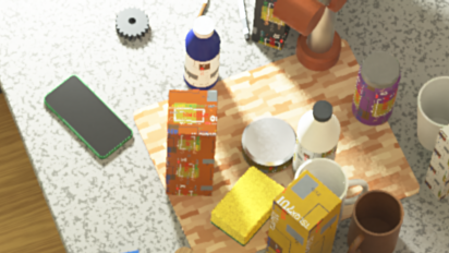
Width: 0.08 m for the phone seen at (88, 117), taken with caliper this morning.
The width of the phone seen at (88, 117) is 0.08 m.
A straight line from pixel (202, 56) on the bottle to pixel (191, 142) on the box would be 0.23 m long.
